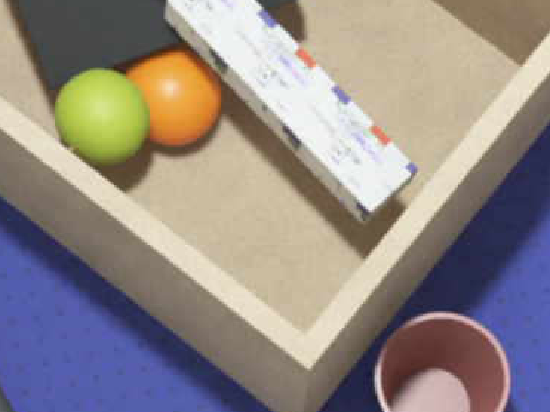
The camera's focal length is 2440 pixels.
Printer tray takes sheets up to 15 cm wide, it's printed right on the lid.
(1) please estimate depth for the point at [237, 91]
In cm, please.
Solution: 153 cm.
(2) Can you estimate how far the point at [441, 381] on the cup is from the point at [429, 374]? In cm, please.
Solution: 1 cm.
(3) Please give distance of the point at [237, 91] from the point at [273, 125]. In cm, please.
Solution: 3 cm.
